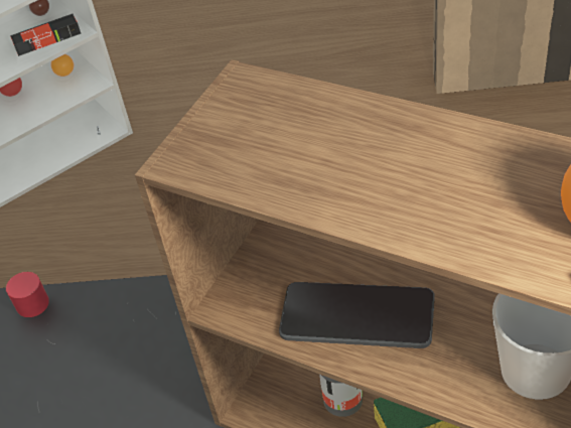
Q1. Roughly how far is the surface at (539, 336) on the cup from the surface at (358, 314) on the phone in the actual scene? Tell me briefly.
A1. Just about 0.18 metres.

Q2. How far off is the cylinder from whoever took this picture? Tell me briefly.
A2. Maybe 1.299 metres.

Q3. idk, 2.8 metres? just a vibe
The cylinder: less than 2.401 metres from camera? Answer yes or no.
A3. yes

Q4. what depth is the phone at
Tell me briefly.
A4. I'd say 0.956 metres.

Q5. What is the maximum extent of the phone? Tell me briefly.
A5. Around 0.154 metres, longest side.

